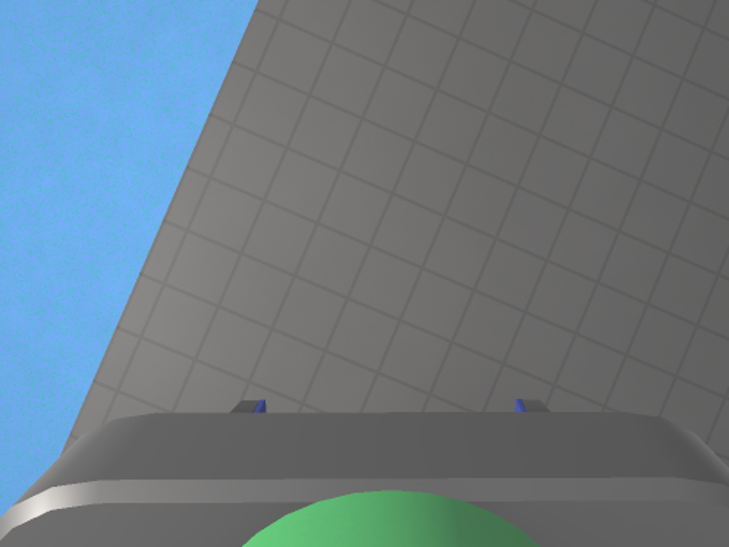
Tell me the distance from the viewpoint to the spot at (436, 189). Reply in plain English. In camera coordinates, the spot at (436, 189) has a depth of 22.9 cm.
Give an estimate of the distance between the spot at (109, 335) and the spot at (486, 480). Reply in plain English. The spot at (109, 335) and the spot at (486, 480) are 112 cm apart.
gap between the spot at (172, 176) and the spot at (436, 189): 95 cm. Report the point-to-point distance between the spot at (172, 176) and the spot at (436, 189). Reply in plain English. Between the spot at (172, 176) and the spot at (436, 189), the distance is 95 cm.
